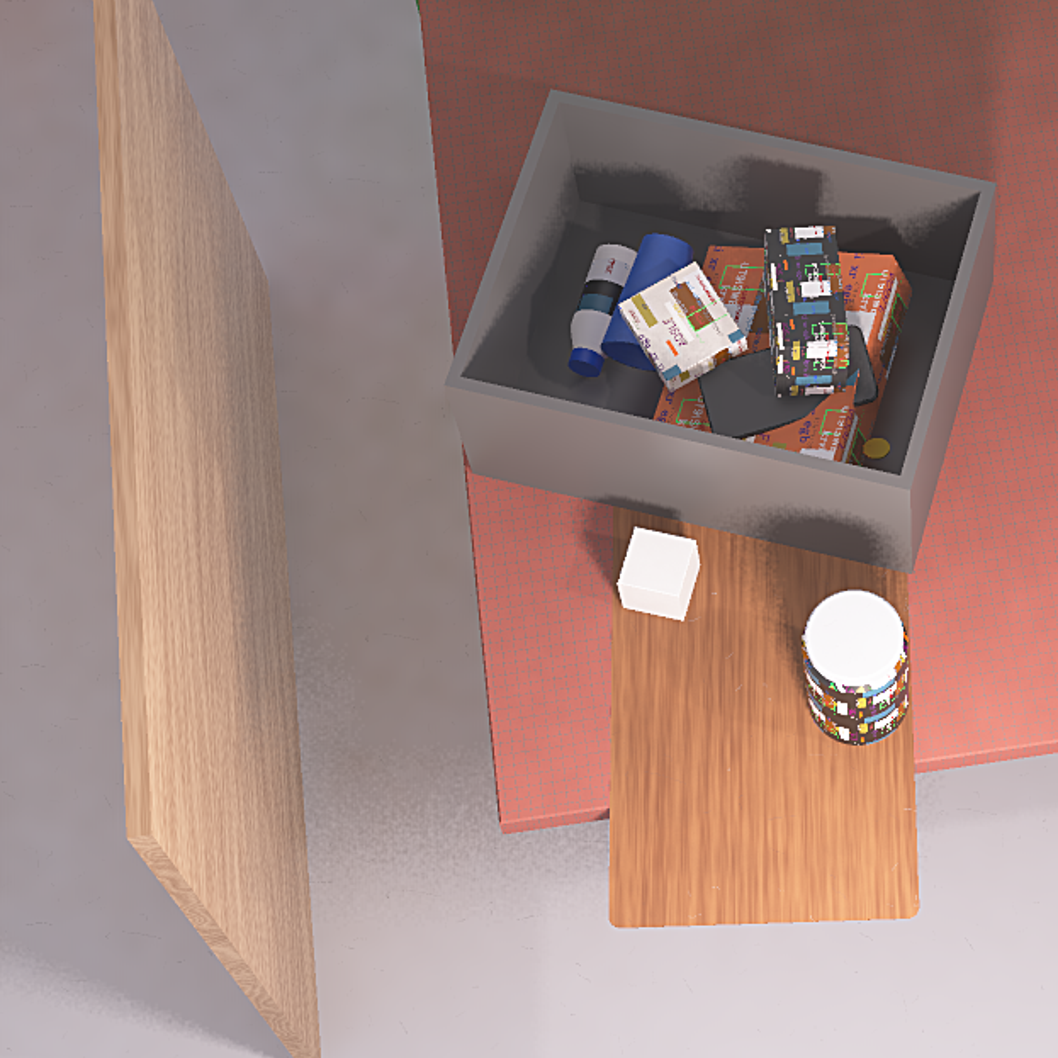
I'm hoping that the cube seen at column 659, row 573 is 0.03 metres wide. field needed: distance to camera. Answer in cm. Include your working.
True size ≈ 6.1 cm
Opposite edges: (624, 564), (693, 582)
Size in the image = √((693 − 624)² + (582 − 564)²) = 71 px
Focal length ≈ 2990 px
Depth = focal length × true size ÷ size in the image = 2990 × 6.1 ÷ 71 = 256.9 cm
